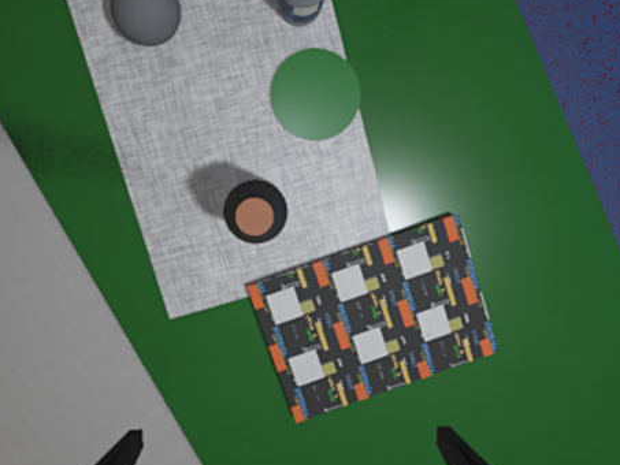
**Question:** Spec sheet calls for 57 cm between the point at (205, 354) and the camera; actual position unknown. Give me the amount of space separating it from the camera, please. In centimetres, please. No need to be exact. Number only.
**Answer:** 55

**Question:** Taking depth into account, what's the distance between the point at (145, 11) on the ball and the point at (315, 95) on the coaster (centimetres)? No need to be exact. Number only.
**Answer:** 19

